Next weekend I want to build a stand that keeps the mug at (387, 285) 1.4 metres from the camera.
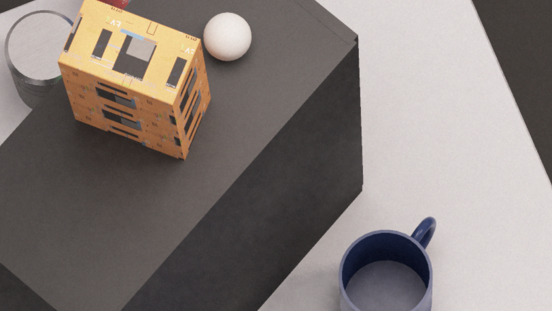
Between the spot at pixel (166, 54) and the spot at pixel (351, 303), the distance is 0.6 metres.
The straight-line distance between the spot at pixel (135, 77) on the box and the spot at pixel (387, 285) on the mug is 0.7 metres.
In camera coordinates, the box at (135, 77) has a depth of 2.8 metres.
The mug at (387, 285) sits 3.4 metres from the camera.
